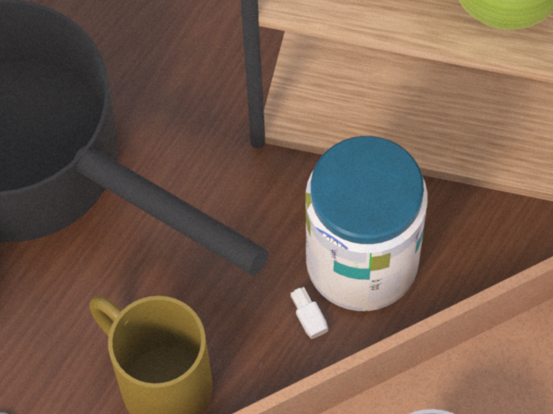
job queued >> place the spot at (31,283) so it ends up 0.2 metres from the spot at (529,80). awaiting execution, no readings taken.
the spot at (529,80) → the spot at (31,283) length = 0.4 metres.
